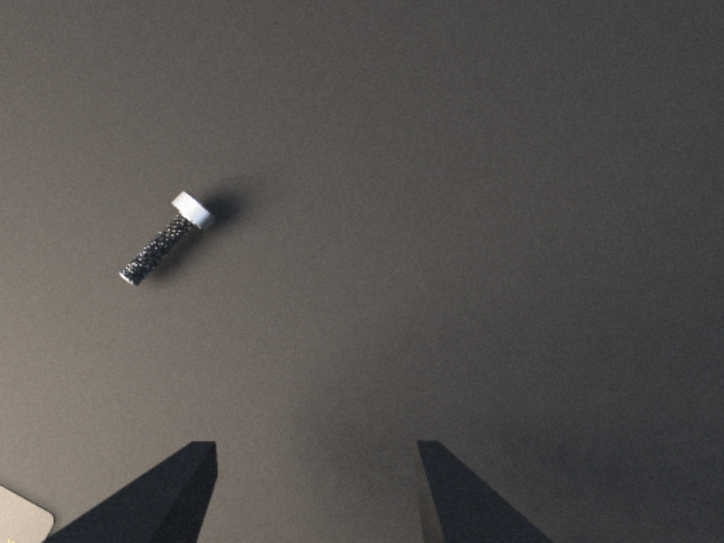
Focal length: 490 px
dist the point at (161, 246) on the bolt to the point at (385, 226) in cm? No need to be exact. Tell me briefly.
roughly 8 cm
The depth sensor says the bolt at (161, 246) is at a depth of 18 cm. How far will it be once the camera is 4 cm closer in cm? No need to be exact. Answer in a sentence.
It works out to 14 cm.
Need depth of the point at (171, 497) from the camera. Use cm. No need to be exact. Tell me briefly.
11 cm from the camera.
